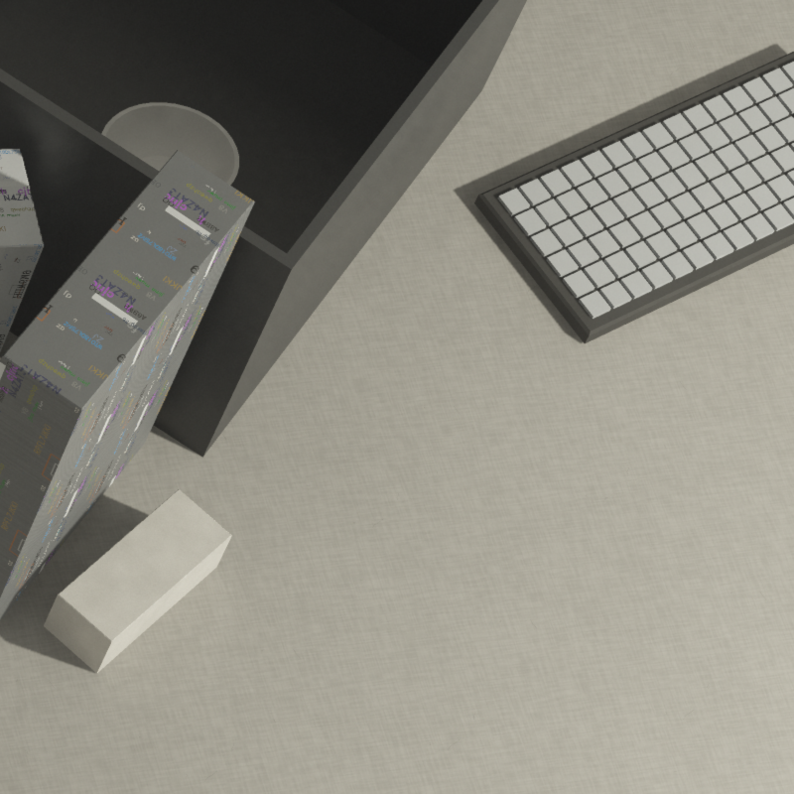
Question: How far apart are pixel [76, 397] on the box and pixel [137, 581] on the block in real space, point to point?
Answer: 26 centimeters

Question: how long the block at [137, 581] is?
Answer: 13 centimeters

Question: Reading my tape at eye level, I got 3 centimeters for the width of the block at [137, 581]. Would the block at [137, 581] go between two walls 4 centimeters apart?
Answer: yes

